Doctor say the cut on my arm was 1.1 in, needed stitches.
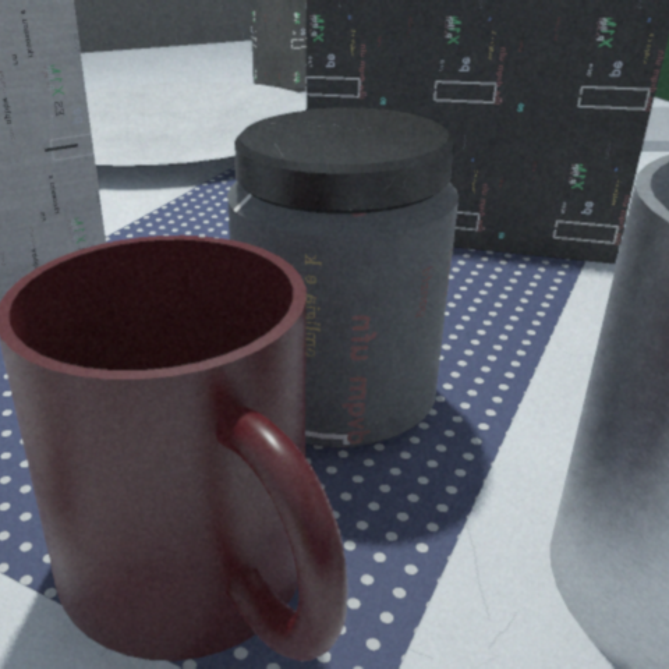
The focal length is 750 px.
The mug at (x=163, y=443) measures 2.7 in across.
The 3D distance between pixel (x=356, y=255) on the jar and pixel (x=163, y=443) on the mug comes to 3.7 in.
